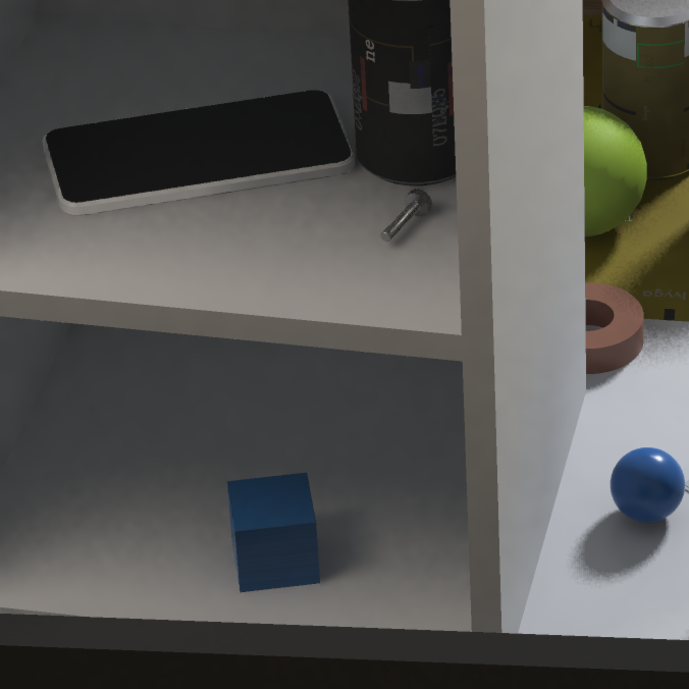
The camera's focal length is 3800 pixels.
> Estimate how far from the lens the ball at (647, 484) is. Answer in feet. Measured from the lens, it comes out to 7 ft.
7
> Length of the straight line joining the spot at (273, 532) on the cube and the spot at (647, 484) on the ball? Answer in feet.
0.7
